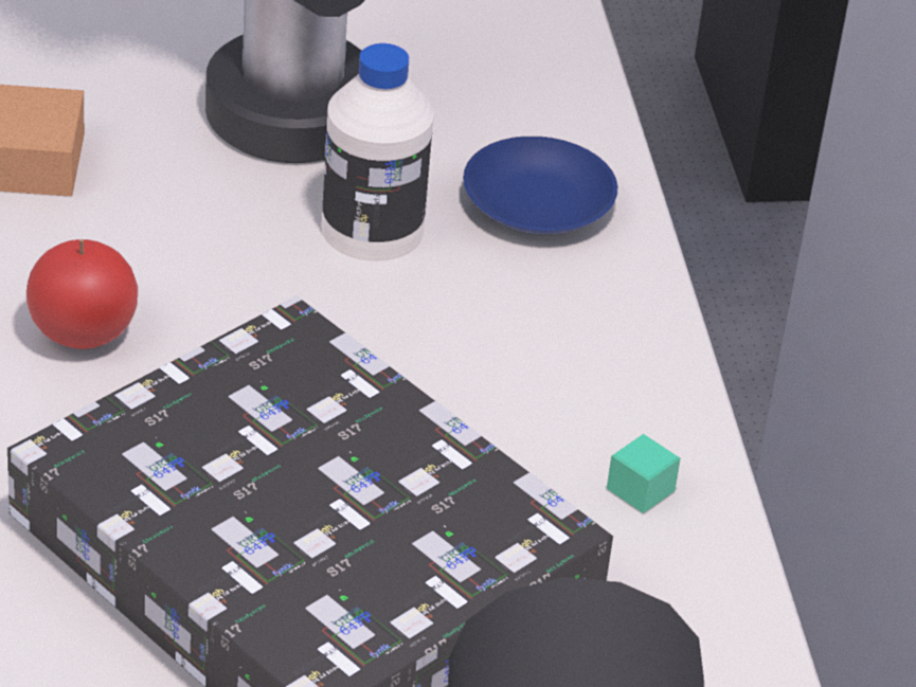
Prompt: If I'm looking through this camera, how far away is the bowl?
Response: Roughly 6.2 feet.

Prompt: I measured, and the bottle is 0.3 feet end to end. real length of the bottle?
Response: It's 0.3 feet long.

